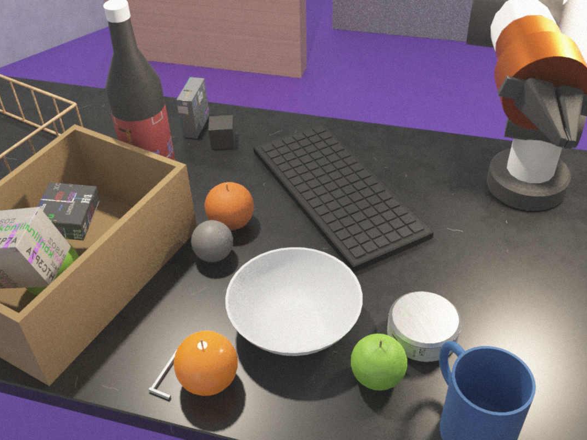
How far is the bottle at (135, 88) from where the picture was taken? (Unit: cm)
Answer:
89.8
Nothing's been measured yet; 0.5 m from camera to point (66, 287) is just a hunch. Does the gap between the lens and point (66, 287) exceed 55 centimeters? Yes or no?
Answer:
yes
